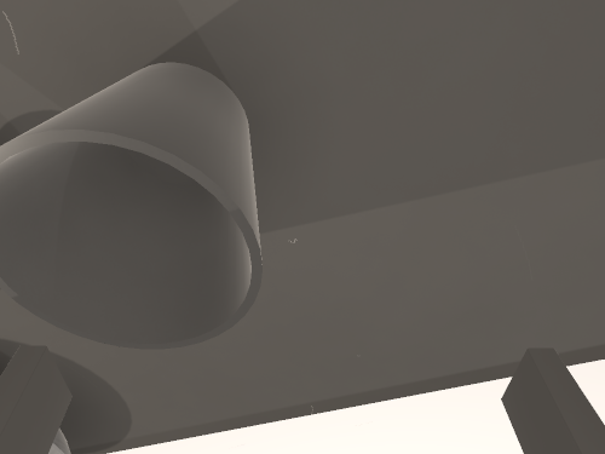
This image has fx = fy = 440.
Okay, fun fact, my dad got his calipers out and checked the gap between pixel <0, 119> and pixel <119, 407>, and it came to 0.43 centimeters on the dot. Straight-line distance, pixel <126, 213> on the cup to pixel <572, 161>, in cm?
approx 18.4 centimeters
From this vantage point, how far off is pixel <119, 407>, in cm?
Around 32.5 centimeters.
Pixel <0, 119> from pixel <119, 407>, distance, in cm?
It looks closer to 23.1 centimeters, so I'd double-check that 0.43 centimeters.
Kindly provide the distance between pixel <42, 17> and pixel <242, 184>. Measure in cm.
About 10.5 centimeters apart.
